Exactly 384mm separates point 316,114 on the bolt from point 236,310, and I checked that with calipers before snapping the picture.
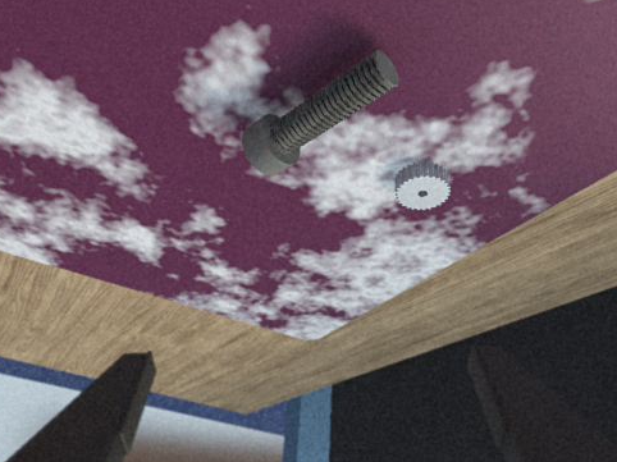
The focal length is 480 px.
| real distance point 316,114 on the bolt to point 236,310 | 384mm |
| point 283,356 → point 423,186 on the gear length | 468mm |
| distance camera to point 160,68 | 325mm |
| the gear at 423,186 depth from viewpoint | 383mm |
